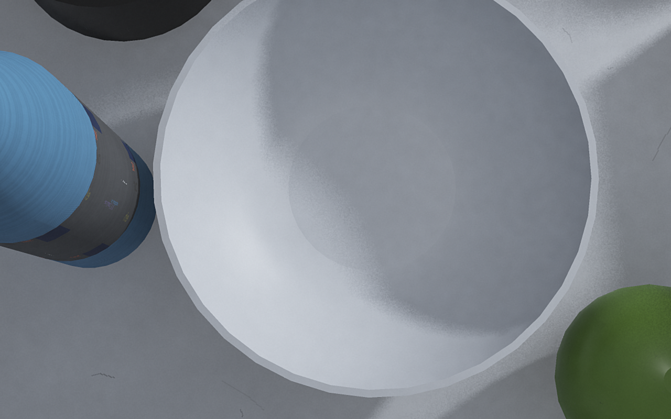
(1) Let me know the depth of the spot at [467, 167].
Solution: Approx. 45.2cm.
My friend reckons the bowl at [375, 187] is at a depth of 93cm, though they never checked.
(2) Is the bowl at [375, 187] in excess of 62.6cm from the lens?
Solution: No.
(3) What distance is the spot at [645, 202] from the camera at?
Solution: Approx. 45.4cm.
